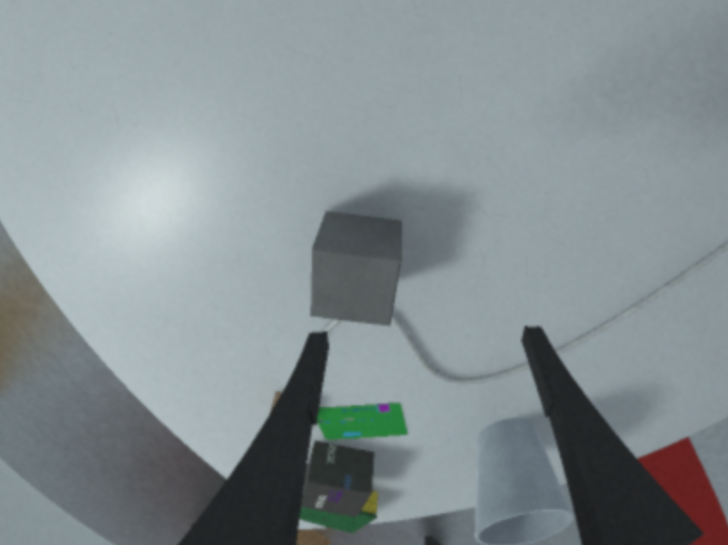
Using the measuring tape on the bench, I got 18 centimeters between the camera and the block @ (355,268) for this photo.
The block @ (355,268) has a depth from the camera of 18 centimeters.
